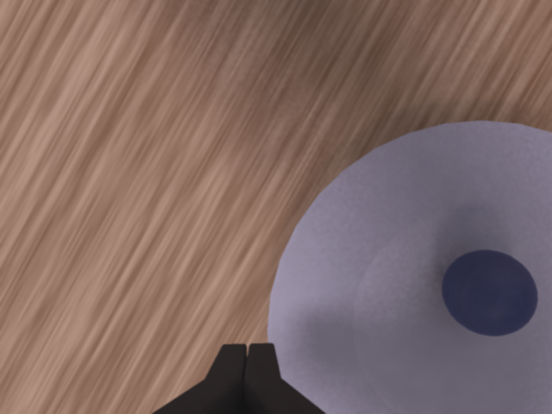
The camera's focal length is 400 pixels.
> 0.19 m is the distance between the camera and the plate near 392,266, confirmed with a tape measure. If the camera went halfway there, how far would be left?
0.095 m.
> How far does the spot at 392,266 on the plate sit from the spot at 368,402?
0.066 m.
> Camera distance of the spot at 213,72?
0.192 m.
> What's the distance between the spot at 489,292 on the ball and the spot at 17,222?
0.215 m.
